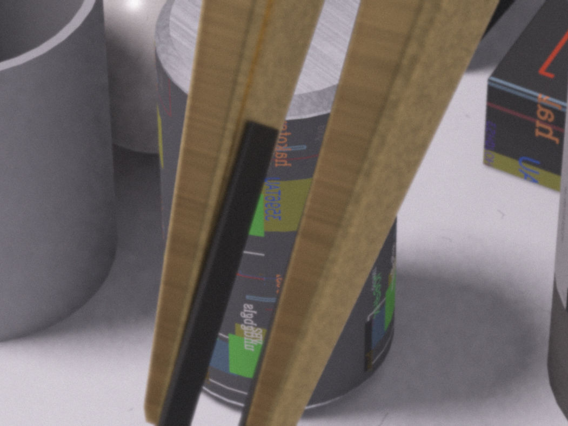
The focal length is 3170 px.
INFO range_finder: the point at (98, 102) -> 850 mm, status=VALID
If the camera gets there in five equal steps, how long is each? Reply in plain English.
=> That would be 170 mm.
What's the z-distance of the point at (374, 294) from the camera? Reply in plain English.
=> That's 840 mm.
